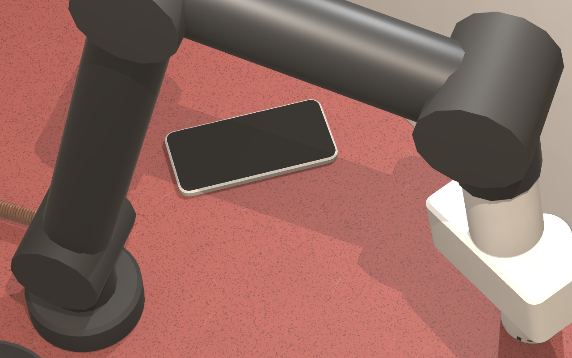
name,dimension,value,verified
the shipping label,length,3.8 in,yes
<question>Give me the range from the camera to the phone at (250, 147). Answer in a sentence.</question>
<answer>Its depth is about 68 in.</answer>
